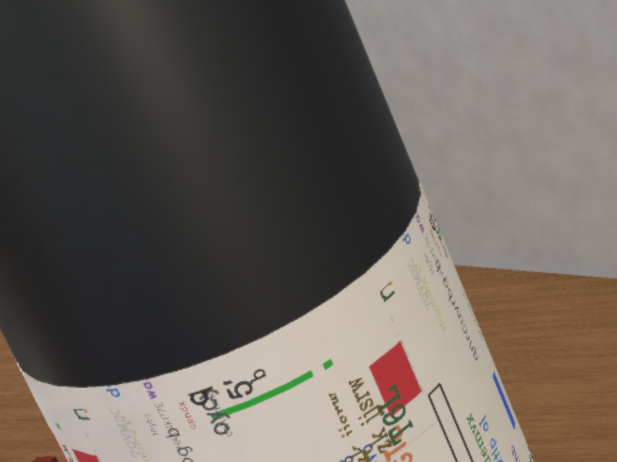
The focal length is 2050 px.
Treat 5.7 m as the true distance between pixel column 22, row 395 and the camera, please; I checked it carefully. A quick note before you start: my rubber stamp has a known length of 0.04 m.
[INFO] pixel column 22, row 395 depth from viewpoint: 5.7 m
